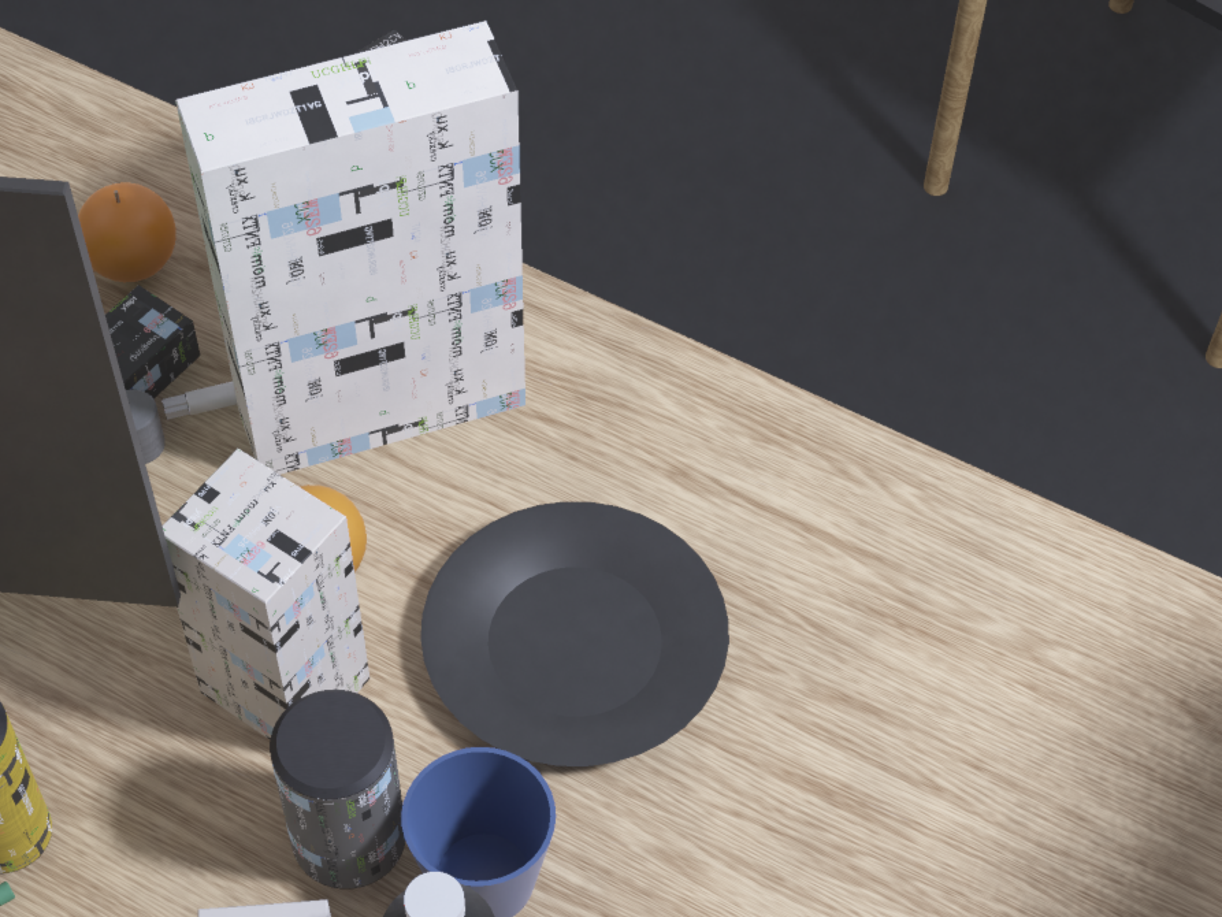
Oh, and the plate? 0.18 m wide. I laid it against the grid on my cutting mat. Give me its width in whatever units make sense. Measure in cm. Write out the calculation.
Physical size = 18.0 cm (given)
Answer: 18.0 cm
